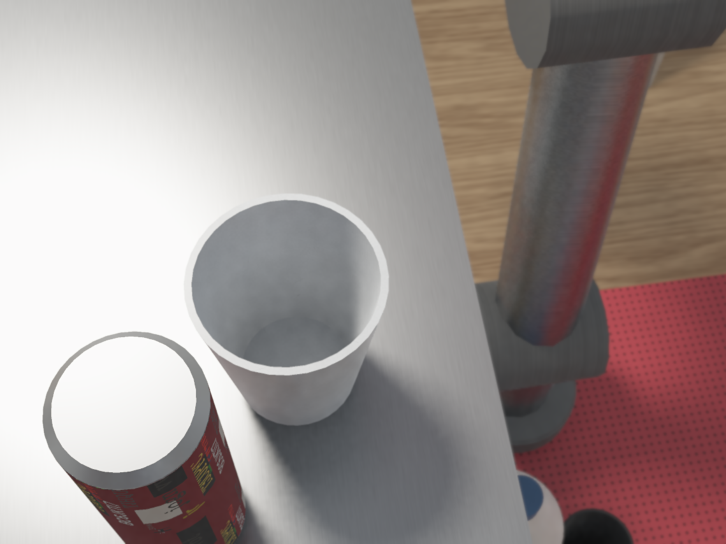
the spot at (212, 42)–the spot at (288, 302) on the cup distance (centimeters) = 18
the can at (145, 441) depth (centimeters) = 31
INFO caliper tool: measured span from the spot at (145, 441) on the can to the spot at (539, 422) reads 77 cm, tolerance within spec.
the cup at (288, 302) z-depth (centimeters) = 46
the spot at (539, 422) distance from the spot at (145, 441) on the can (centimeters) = 77
